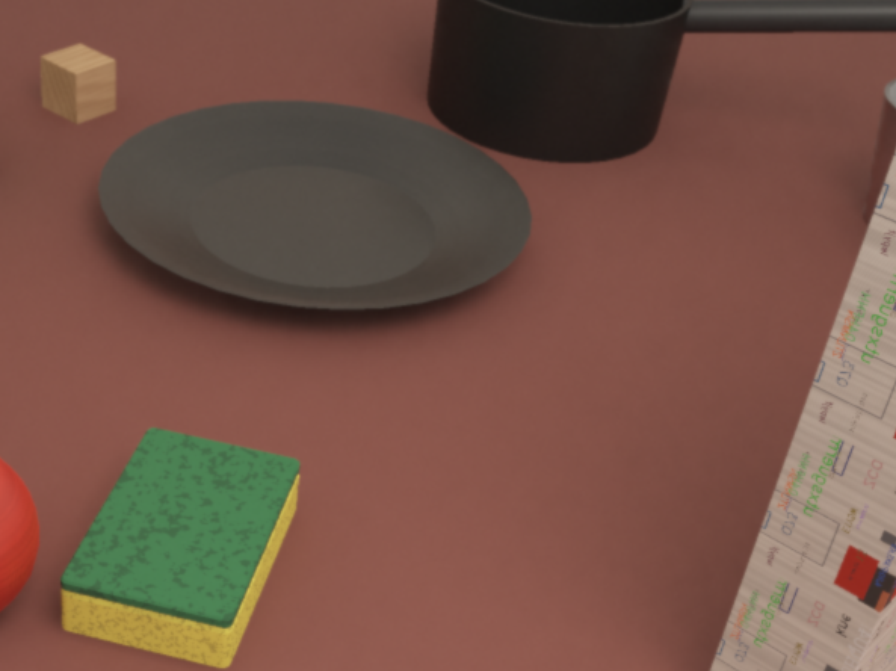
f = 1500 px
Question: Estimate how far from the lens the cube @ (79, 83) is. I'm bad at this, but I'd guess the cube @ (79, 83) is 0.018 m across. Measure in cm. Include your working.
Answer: True span ≈ 4.9 cm
Edge pixels: (41, 83), (115, 83)
Apparent span = 115 − 41 = 74 px
Distance = focal length × true span ÷ apparent span = 1500 × 4.9 ÷ 74 = 99.3 cm
